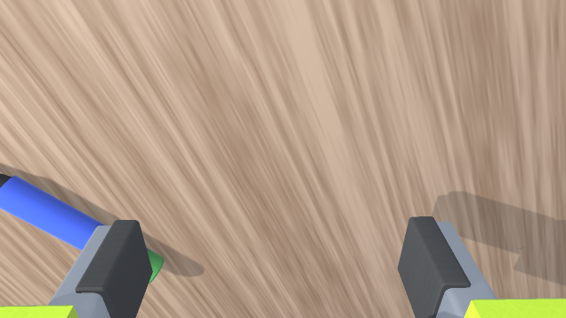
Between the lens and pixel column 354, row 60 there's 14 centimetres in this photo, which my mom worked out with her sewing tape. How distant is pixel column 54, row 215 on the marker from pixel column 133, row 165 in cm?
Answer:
4.3 centimetres.
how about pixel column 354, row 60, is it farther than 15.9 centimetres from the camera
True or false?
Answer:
False.
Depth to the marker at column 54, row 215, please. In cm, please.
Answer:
16.6 centimetres.
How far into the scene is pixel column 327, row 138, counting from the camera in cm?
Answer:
15.7 centimetres.
